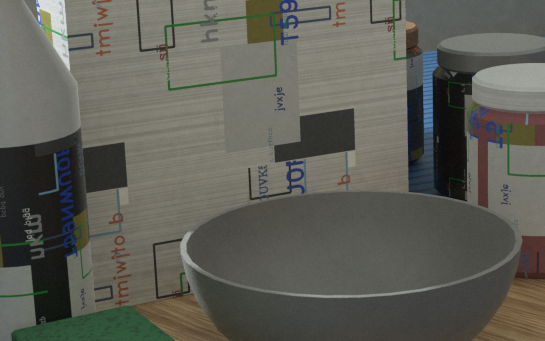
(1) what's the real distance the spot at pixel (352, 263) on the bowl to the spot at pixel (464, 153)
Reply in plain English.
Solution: The distance is about 0.198 m.
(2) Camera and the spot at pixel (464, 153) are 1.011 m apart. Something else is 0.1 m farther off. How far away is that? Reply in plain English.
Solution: That comes to 1.111 m.
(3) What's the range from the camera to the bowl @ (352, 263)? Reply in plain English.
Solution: 0.829 m.
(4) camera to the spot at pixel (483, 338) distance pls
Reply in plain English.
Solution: 0.783 m.
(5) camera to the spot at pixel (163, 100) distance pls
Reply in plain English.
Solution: Depth: 0.833 m.
